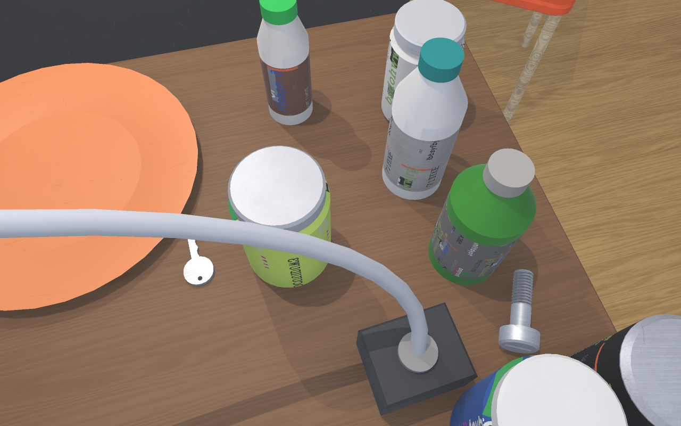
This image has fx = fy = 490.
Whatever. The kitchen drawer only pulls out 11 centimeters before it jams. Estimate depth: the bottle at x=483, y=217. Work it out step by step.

Real size ~ 5.9 cm
Edges: (451, 189), (517, 241)
Size in the image = sqrt((517 - 451)**2 + (241 - 189)**2) = 84 px
Distance from the camera = focal length * real size / size in the image = 490 * 5.9 / 84 = 34.4 cm
